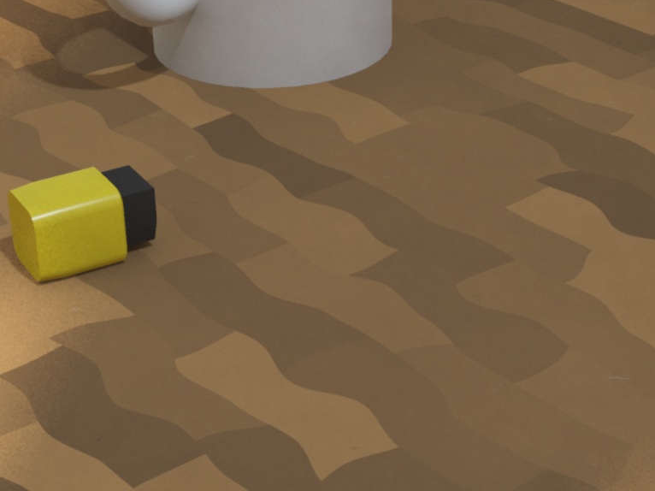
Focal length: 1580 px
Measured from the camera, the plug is 36 cm away.
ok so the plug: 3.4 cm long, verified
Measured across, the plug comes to 2.3 cm.
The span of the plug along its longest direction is 3.4 cm.
